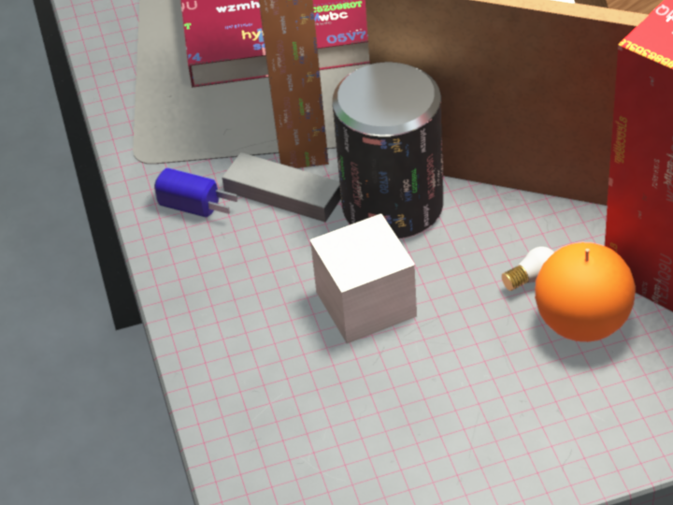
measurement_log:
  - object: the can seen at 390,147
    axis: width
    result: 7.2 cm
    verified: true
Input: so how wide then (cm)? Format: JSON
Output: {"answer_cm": 7.2}
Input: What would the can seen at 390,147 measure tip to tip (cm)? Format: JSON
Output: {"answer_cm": 11.5}
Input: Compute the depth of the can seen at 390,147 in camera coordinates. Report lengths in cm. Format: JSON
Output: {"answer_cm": 109.2}
